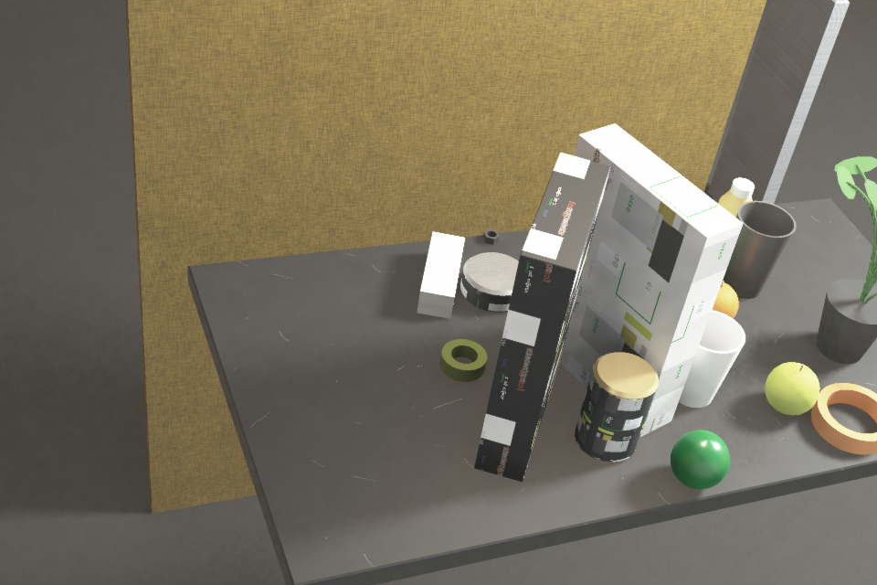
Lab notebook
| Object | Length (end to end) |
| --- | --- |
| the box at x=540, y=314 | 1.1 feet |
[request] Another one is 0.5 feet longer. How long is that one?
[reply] Going by the figure you gave, it's 1.6 feet.
